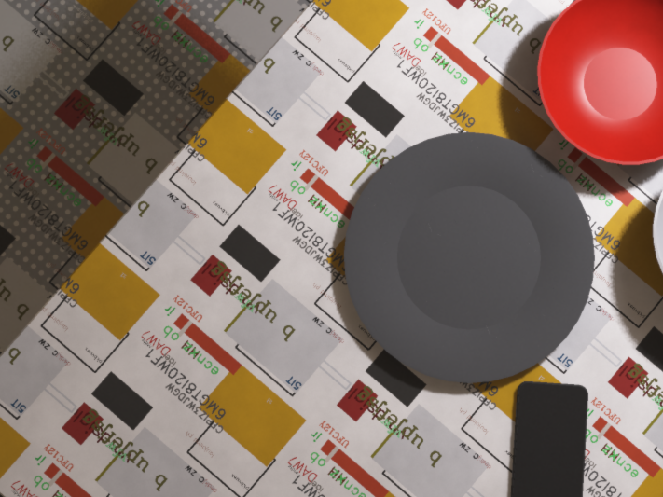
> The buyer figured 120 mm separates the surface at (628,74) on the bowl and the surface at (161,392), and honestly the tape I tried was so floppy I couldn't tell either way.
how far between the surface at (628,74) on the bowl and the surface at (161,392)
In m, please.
0.61
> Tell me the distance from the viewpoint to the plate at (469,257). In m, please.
1.47
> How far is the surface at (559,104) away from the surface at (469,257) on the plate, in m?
0.19
